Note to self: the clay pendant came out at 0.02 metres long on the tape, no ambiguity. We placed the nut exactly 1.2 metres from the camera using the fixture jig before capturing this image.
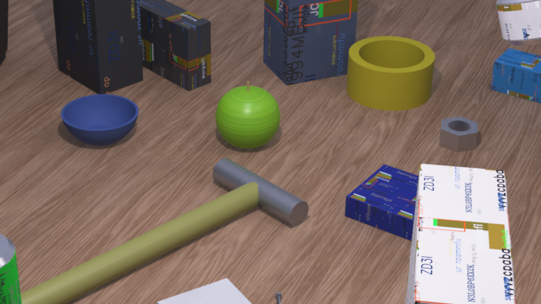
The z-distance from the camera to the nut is 1.2 metres.
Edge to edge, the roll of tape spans 0.1 metres.
